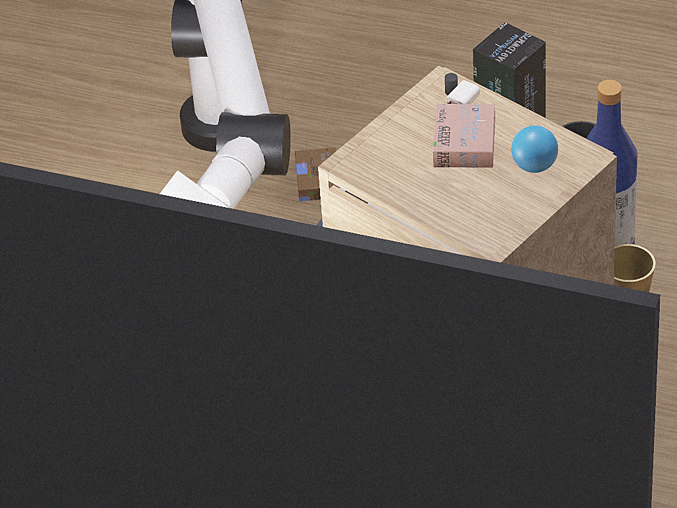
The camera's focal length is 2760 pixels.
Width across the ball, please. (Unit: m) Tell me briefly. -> The width of the ball is 0.06 metres.
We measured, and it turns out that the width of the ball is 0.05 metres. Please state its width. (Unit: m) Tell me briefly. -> Edge to edge, the ball spans 0.05 metres.
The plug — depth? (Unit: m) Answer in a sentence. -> The camera sees the plug at a depth of 3.04 metres.
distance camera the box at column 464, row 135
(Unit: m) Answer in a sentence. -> The scene depth at the box at column 464, row 135 is 2.98 metres.
